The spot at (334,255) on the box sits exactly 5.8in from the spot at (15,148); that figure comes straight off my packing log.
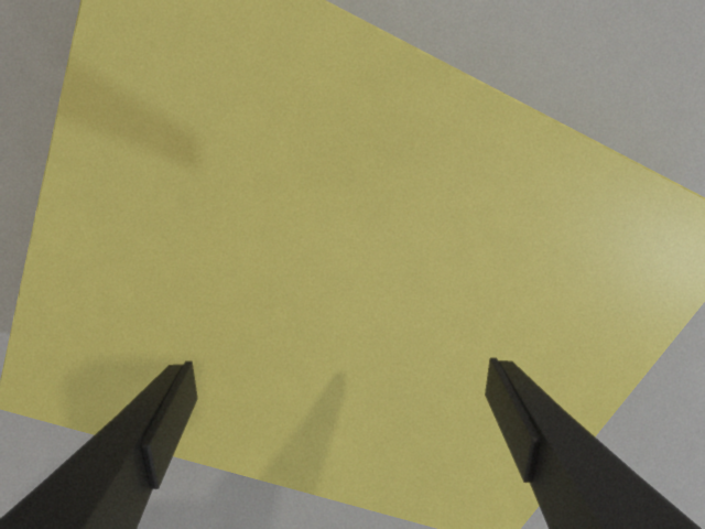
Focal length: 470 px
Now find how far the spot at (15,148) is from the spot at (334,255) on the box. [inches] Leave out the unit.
5.8
